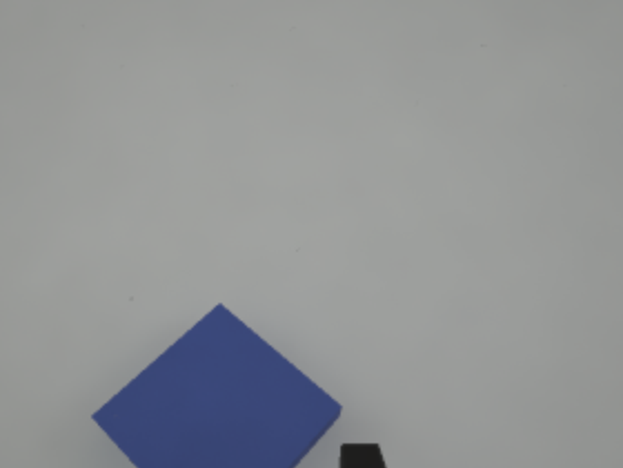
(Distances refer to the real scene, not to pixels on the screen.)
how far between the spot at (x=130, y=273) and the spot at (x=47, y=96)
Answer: 11 cm
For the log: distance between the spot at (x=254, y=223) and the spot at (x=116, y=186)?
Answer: 5.9 cm
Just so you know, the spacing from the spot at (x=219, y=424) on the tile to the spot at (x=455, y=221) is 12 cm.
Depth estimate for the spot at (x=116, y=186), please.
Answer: 22.4 cm
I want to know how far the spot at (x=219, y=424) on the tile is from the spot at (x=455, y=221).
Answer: 12 cm
